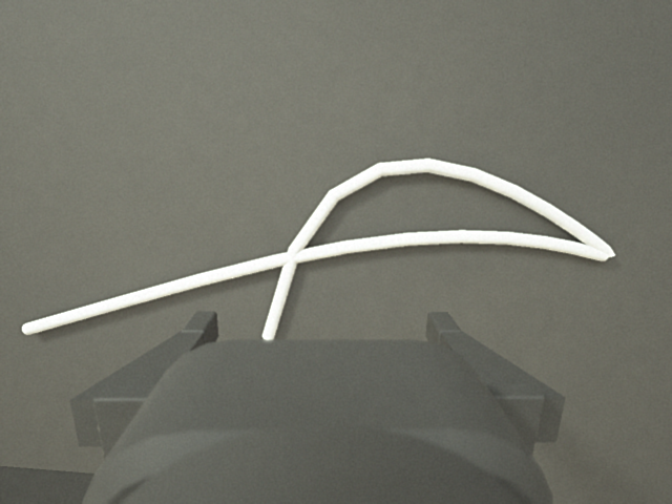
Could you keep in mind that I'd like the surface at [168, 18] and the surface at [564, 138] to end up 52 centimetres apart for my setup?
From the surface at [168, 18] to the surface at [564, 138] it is 17 centimetres.
